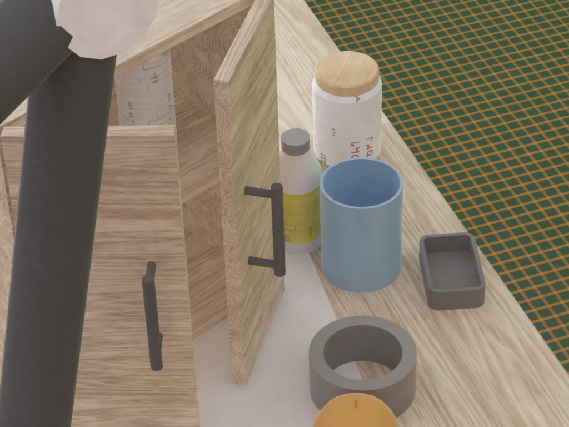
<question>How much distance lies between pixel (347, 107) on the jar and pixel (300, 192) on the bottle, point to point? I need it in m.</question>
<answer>0.15</answer>
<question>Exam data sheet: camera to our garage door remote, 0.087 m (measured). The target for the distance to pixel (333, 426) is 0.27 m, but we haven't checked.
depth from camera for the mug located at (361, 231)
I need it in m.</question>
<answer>1.8</answer>
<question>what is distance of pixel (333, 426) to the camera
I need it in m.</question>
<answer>1.61</answer>
